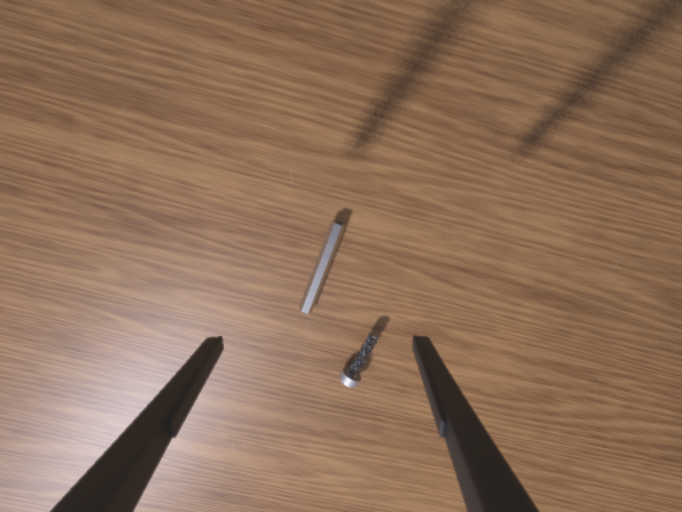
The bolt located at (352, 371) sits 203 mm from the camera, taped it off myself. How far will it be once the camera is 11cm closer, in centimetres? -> 9.3cm
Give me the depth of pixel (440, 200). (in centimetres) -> 18.2cm
